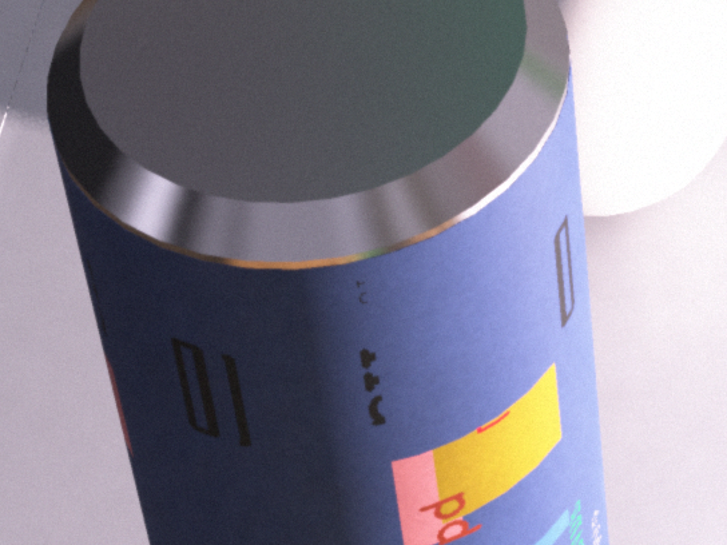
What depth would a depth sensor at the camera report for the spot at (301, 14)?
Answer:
13.5 inches.
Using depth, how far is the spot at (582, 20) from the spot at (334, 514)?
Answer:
5.3 inches.
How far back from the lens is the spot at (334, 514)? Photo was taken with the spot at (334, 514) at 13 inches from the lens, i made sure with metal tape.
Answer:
13 inches.
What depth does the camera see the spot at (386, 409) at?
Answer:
12.6 inches.
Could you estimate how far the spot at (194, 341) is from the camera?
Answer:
12.4 inches.
